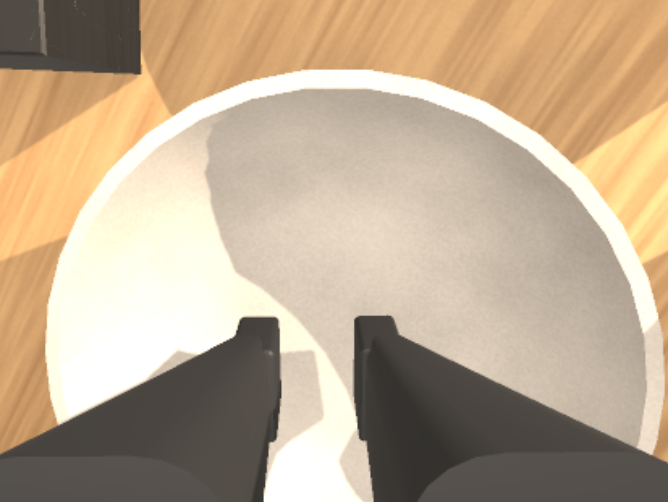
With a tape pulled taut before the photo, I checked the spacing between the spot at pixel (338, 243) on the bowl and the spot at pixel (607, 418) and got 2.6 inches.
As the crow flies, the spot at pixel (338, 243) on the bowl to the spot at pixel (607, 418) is 2.6 inches.
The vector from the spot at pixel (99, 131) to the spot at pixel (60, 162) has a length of 0.5 inches.
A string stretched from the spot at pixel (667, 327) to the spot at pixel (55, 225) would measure 5.8 inches.
